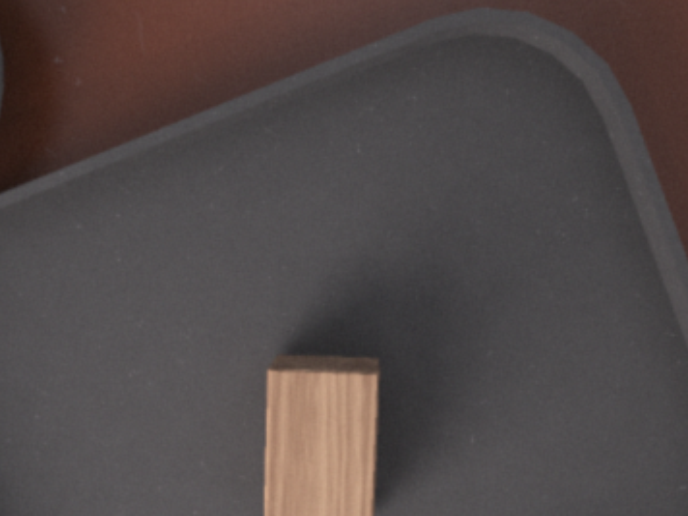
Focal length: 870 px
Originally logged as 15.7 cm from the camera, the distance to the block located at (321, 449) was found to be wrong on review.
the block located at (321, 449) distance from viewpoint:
25.6 cm.
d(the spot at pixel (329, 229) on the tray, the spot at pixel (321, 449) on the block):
7 cm.
